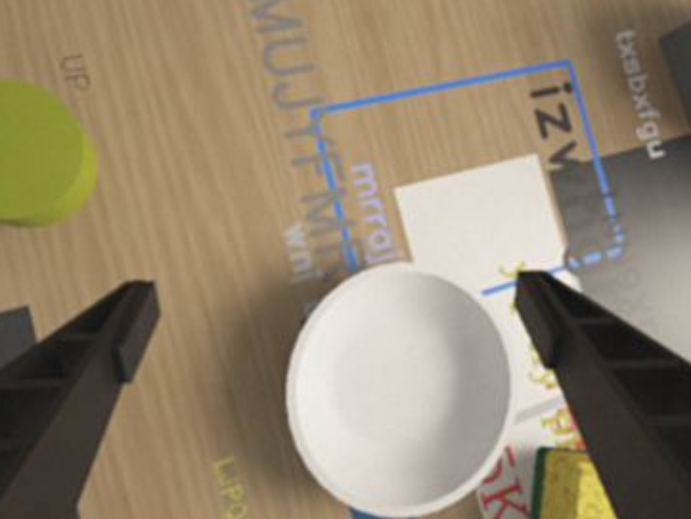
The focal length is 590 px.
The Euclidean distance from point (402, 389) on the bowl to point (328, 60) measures 125mm.
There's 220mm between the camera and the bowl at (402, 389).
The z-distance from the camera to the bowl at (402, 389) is 220mm.
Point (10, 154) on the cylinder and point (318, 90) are 105mm apart.
